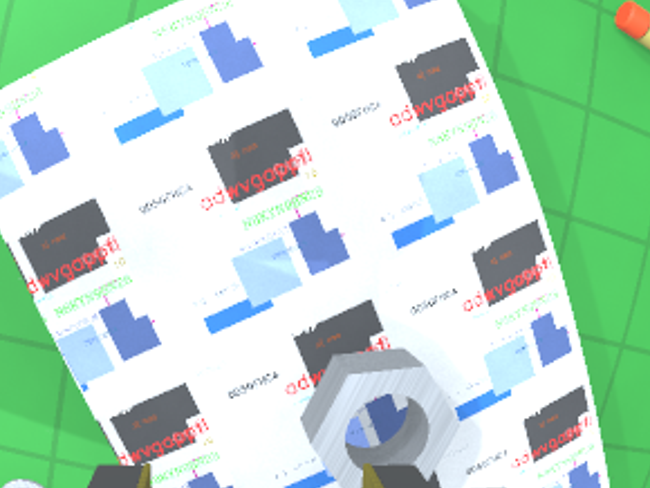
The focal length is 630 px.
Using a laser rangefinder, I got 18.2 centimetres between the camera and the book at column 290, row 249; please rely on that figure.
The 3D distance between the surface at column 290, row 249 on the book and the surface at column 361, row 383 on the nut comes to 4.4 centimetres.
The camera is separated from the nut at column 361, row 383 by 16.8 centimetres.
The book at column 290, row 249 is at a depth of 18.2 centimetres.
